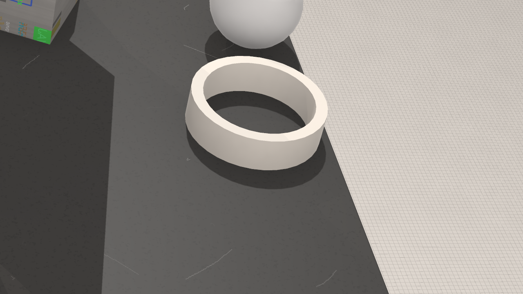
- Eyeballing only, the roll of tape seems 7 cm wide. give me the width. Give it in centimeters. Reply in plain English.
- I'd put it at 9 cm.
